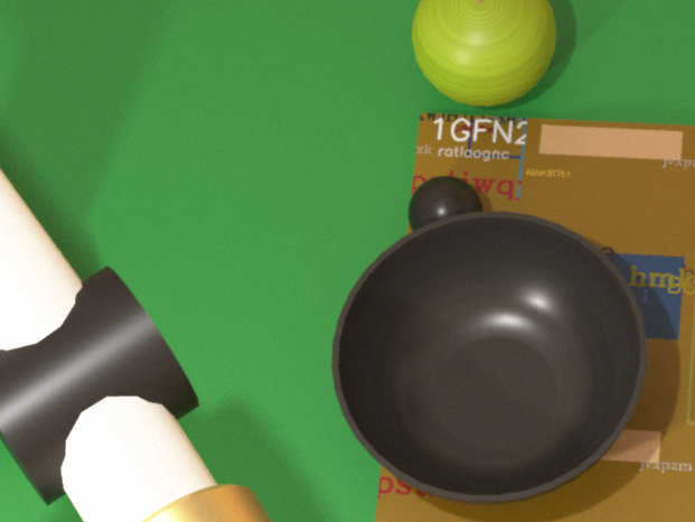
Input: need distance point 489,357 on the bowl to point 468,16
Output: approx 15.9 centimetres
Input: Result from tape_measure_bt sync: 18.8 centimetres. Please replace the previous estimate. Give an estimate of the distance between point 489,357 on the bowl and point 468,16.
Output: That's given as 18.8 centimetres.
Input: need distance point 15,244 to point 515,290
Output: Straight line: 42.2 centimetres.
